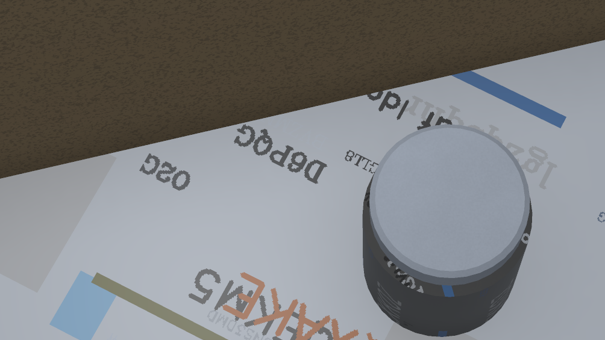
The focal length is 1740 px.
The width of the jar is 0.061 m.
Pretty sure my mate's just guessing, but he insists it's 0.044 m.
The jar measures 0.061 m across.
